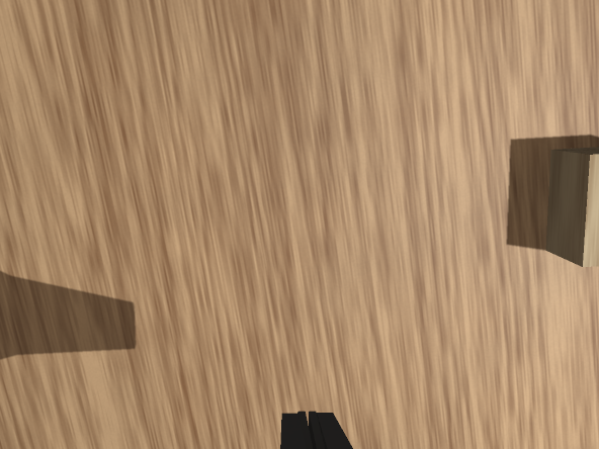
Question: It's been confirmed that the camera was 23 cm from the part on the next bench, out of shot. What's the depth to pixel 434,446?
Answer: 21 cm

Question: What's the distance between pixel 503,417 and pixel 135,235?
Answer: 14.6 cm

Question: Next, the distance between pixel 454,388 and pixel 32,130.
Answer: 16.8 cm

